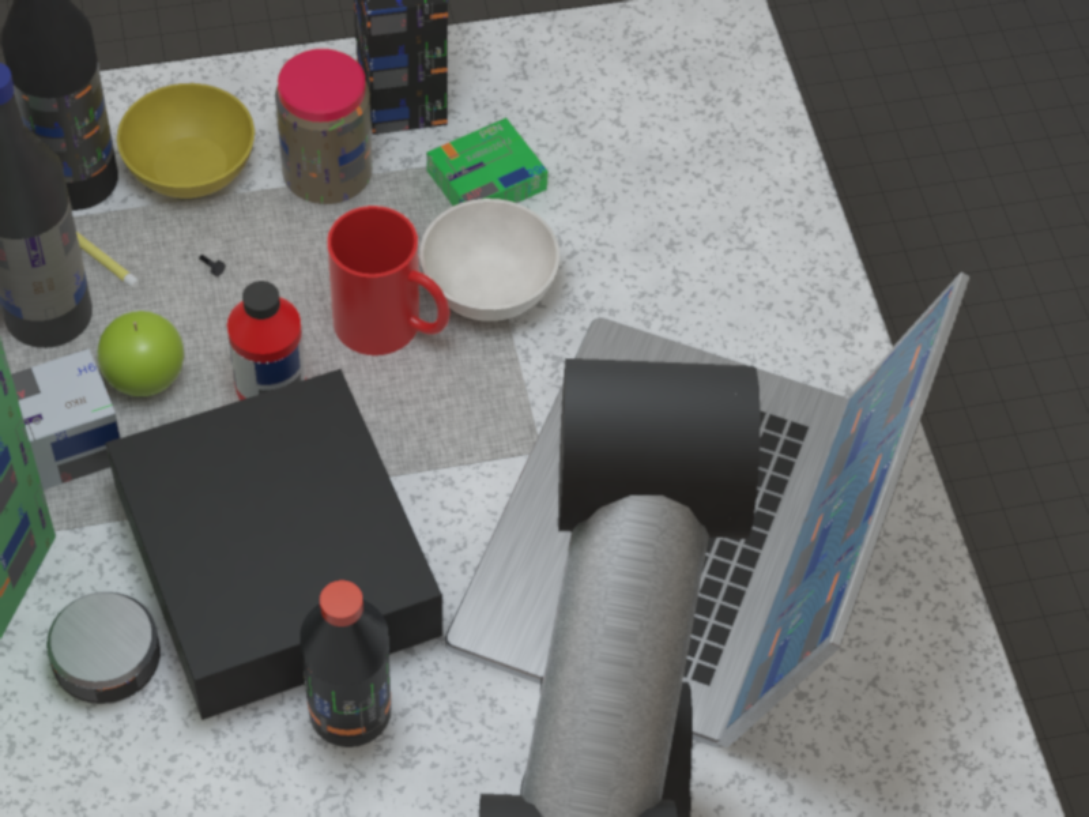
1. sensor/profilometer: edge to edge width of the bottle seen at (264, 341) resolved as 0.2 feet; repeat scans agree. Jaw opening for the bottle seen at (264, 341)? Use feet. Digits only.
0.2
